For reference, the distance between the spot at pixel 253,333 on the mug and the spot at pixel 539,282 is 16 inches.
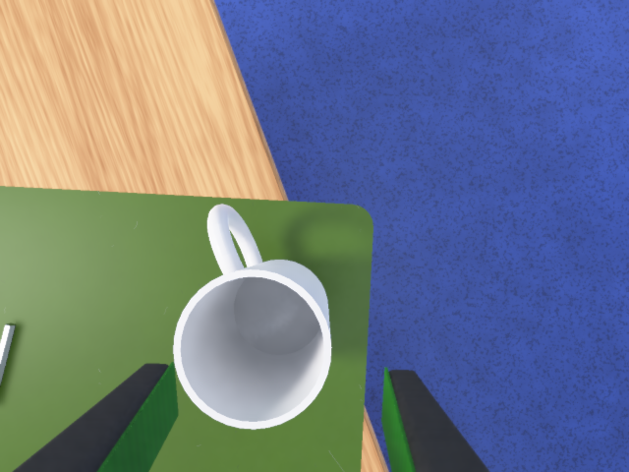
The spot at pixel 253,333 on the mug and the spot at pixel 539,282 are 16 inches apart.
